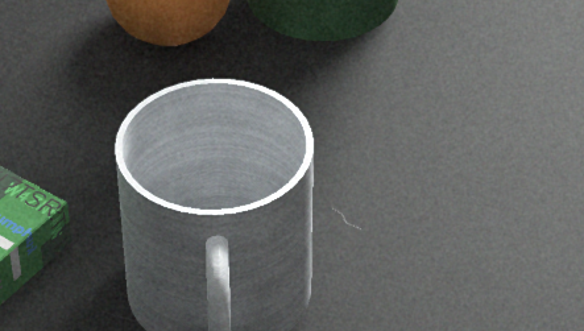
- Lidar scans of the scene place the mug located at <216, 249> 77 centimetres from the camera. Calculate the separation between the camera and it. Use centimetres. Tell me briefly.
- Depth: 77 centimetres.
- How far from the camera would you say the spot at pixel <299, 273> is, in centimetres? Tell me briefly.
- The depth is 82.5 centimetres.
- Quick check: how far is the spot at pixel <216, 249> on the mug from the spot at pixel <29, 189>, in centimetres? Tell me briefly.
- It comes to 13.5 centimetres.
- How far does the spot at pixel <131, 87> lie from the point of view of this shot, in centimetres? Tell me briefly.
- That's 95.9 centimetres.
